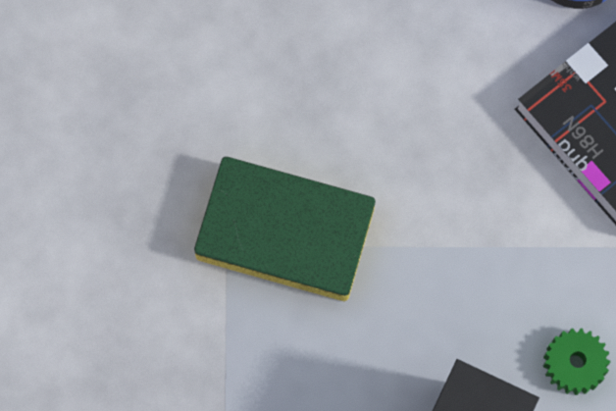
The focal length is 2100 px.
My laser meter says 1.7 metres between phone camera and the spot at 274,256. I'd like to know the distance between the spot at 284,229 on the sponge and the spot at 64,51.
0.25 metres
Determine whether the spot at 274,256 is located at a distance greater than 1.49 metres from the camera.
Yes
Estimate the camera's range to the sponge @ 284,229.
1.71 metres
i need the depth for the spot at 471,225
1.74 metres
